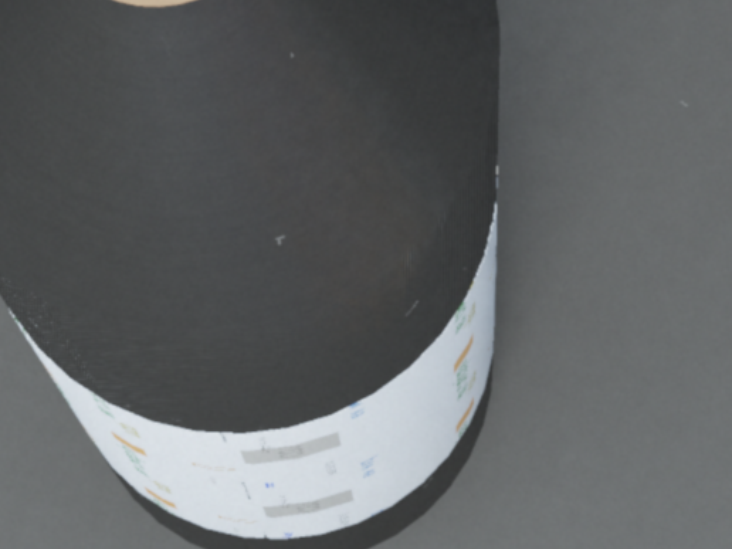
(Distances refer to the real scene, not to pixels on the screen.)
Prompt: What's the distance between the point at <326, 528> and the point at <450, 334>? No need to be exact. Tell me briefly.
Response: roughly 11 centimetres

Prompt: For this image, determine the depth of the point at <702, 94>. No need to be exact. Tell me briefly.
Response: That's 72 centimetres.

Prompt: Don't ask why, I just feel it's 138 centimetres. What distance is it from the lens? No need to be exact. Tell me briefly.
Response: I'd say 72 centimetres.

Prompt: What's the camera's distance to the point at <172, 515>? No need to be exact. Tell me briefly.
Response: Its depth is about 66 centimetres.

